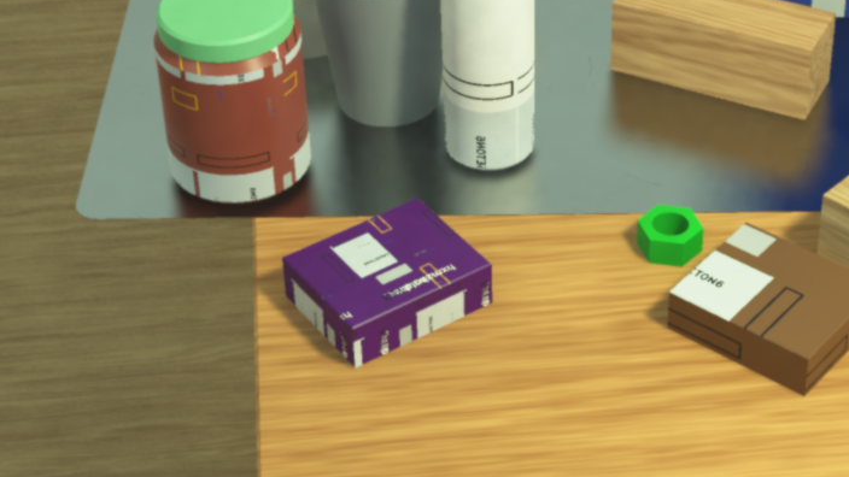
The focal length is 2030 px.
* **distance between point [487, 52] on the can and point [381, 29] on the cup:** 74 mm
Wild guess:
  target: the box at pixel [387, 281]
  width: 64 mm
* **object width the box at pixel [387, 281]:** 95 mm
